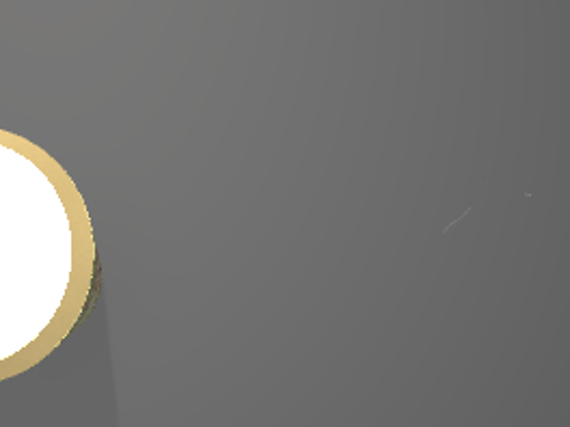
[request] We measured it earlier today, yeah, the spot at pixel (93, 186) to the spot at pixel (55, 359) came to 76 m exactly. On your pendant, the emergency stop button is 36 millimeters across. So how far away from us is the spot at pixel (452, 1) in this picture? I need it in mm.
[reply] roughly 308 millimeters
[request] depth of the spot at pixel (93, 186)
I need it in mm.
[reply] roughly 232 millimeters
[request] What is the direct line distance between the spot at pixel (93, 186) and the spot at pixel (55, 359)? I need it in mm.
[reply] Roughly 76 millimeters. The 76 m figure must have the wrong number or unit.
